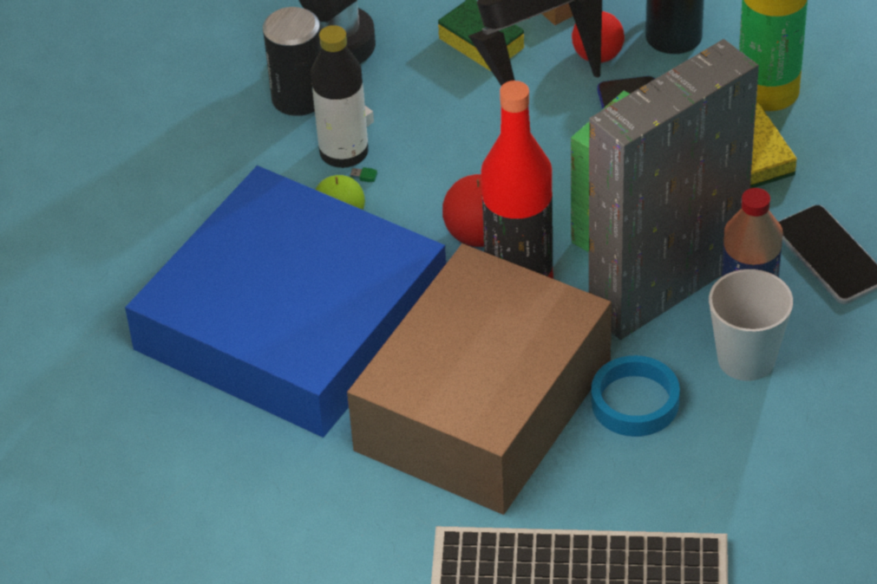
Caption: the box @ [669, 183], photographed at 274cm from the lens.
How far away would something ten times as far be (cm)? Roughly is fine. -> 2740
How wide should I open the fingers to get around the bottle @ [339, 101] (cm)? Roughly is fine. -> 6
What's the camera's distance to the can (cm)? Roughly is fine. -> 303
